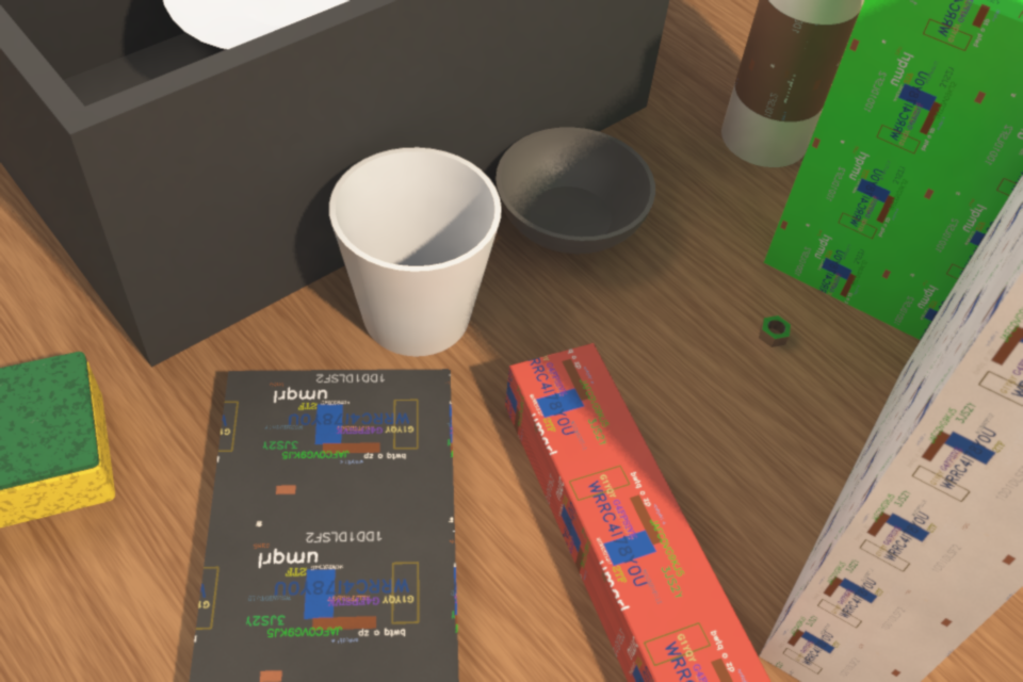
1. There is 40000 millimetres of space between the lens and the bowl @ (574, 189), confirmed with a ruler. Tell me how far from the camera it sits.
I think there's been a mix-up: it looks like 687 millimetres, not 40000 millimetres.
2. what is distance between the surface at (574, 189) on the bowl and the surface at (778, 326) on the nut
It's about 159 millimetres.
